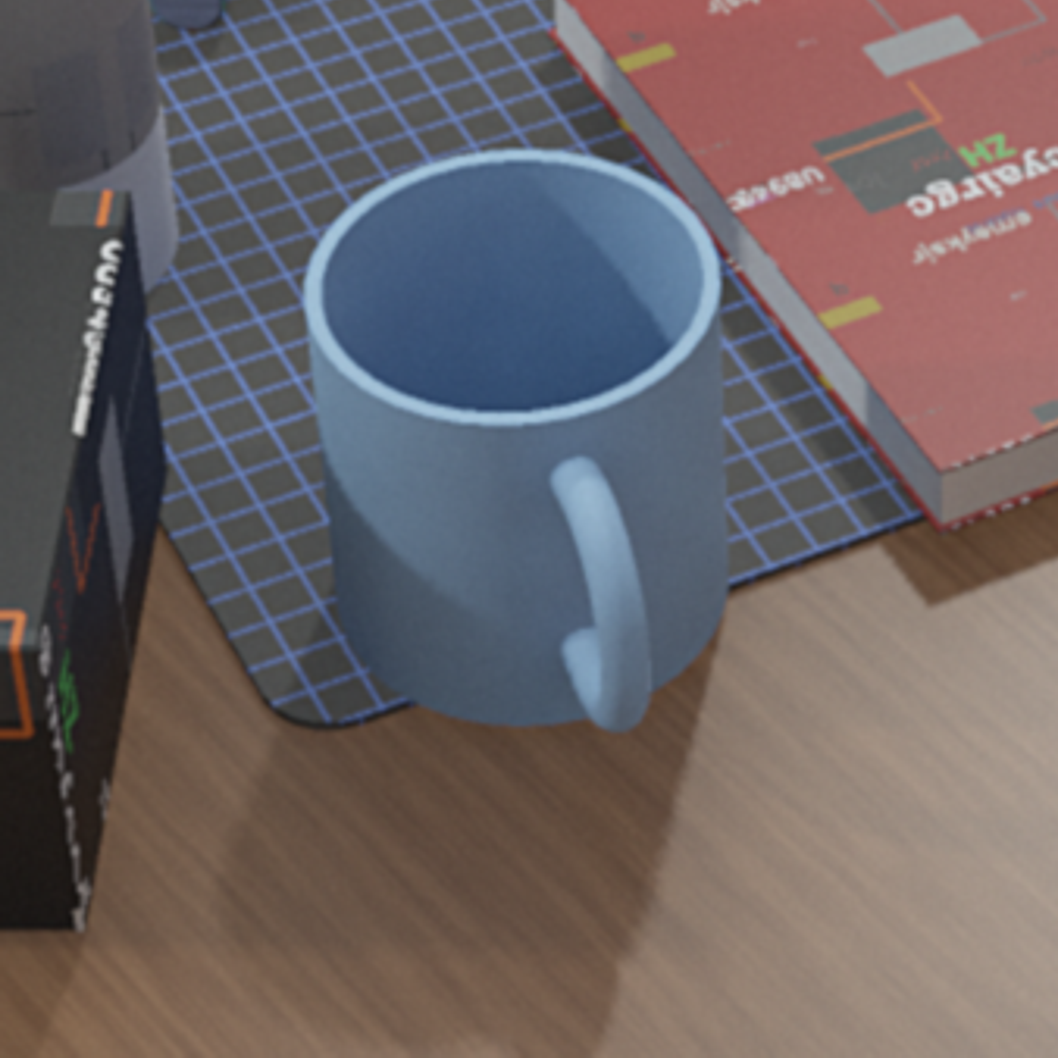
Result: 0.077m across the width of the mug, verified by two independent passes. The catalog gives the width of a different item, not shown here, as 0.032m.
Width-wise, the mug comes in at 0.077m.
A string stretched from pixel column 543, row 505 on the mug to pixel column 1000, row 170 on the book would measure 0.177m.
